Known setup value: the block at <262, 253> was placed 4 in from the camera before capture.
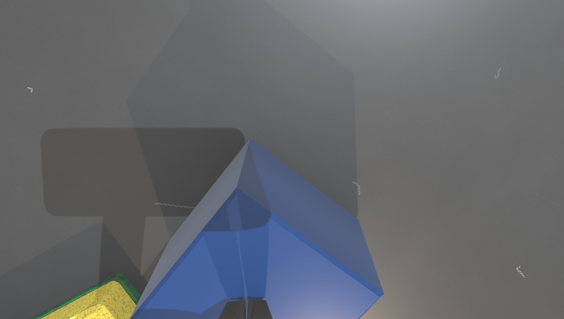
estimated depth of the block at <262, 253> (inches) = 4
